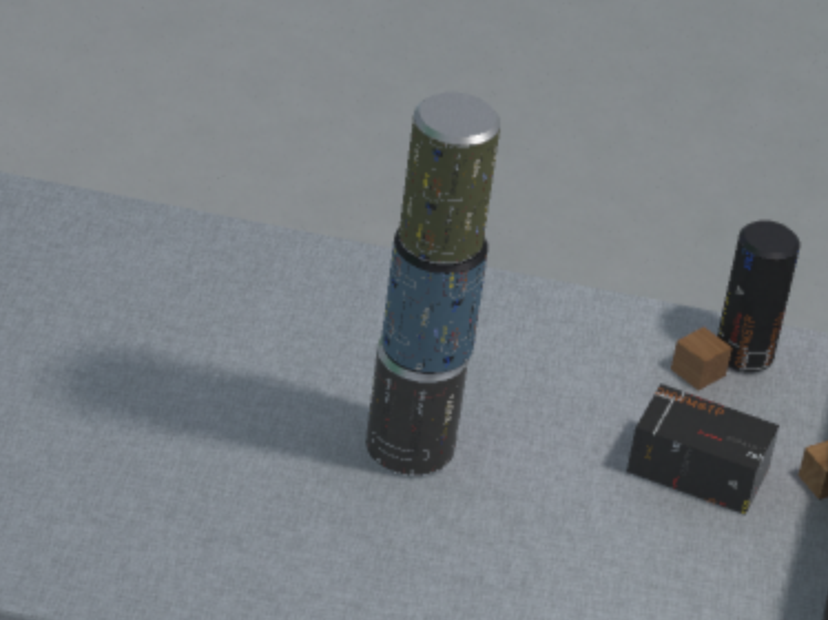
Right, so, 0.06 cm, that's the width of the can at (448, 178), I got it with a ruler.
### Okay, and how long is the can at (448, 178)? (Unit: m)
About 0.13 metres.

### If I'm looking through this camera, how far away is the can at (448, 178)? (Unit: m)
Roughly 2.11 metres.

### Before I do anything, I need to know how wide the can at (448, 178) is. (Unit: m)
It looks closer to 0.06 metres, so I'd double-check that 0.06 cm.

